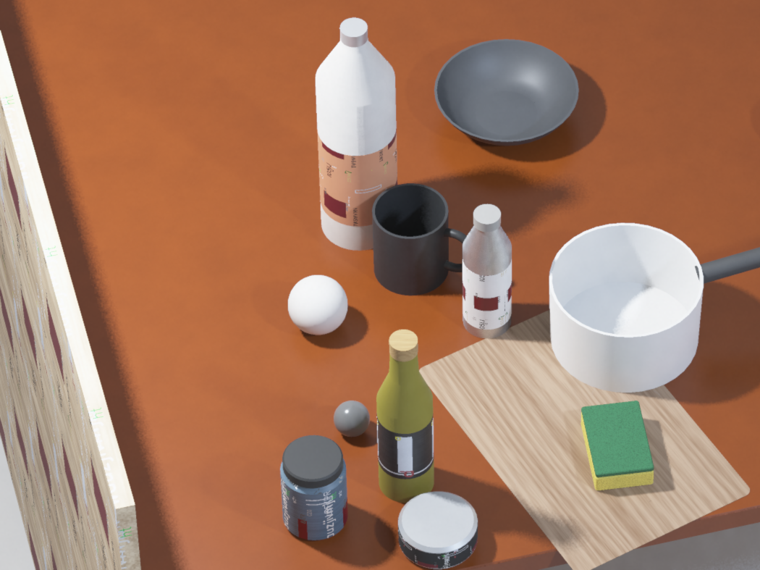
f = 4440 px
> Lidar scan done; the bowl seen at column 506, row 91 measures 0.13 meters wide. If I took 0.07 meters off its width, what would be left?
0.06 meters
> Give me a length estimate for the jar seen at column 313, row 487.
0.09 meters
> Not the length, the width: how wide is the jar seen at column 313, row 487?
0.05 meters
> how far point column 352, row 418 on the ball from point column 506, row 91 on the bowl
0.44 meters
